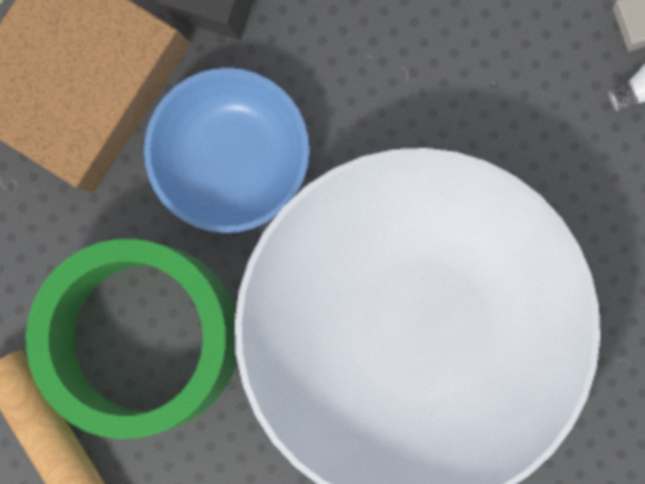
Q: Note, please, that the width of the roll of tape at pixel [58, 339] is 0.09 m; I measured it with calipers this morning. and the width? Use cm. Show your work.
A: True size = 9.0 cm, as given
Answer: 9.0 cm
